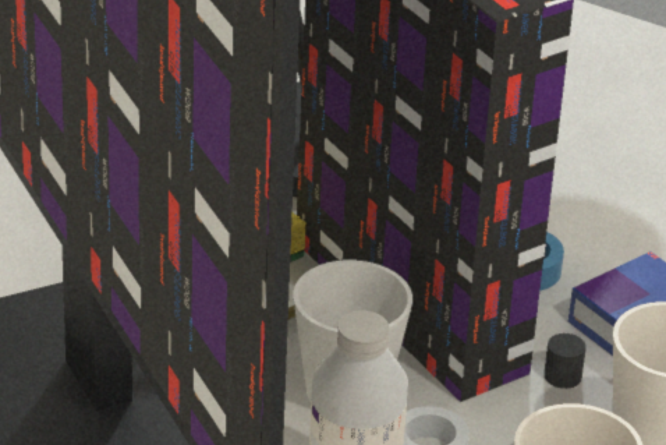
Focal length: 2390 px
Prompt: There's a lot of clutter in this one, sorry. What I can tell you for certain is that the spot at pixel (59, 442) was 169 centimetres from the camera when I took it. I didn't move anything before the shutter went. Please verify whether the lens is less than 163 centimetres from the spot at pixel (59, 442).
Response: no

